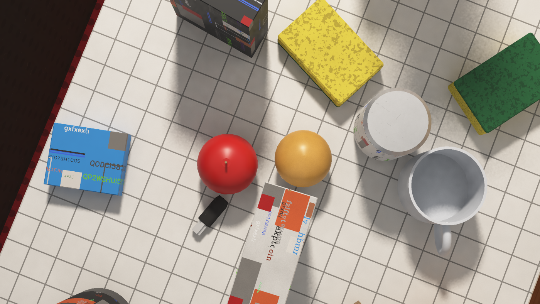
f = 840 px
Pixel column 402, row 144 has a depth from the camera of 90.7 centimetres.
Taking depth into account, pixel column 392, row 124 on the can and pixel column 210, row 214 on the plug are 24.4 centimetres apart.
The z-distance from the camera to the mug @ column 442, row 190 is 101 centimetres.
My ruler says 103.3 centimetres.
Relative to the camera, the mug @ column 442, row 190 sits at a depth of 103.3 centimetres.
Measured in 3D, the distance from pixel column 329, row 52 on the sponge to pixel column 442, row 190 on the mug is 21.9 centimetres.
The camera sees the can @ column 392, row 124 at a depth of 92.9 centimetres.
